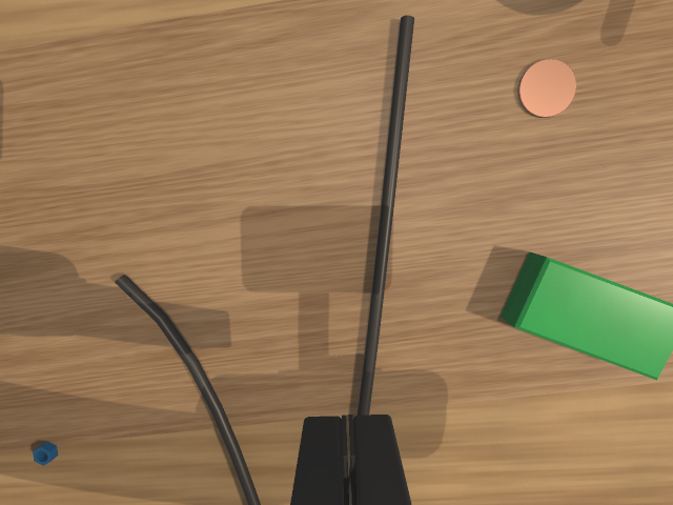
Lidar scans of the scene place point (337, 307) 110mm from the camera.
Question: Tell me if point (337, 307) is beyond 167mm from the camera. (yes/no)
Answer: No.

